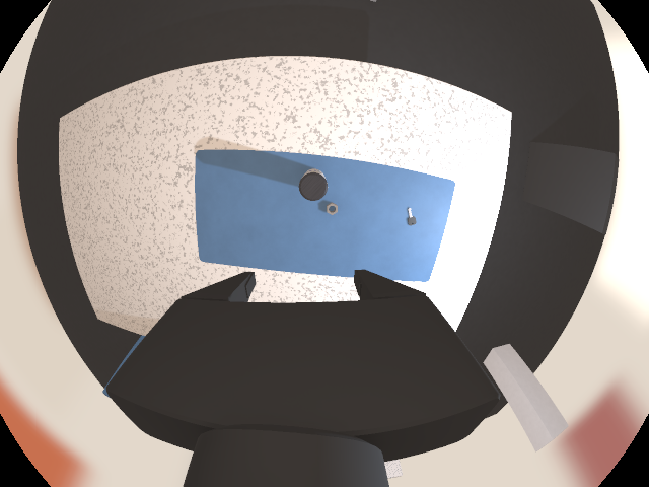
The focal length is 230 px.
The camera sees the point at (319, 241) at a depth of 59 cm.
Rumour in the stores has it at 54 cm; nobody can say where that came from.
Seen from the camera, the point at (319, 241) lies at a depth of 59 cm.
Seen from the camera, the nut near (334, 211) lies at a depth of 55 cm.
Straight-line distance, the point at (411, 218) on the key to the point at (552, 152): 163 cm.
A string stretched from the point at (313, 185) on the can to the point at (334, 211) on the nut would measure 16 cm.
